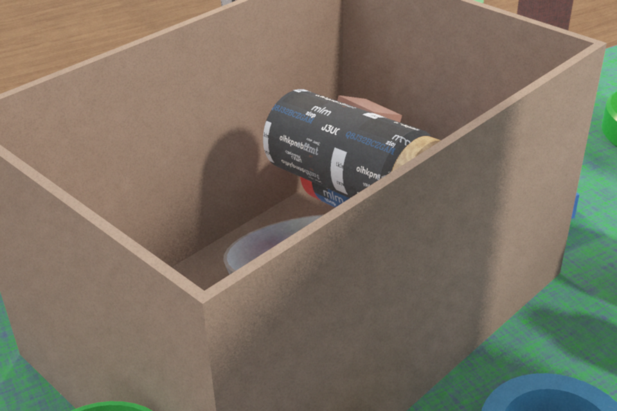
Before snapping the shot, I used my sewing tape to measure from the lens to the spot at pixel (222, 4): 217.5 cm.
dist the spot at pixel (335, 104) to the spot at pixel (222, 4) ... 160.3 cm
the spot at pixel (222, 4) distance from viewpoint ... 217.5 cm
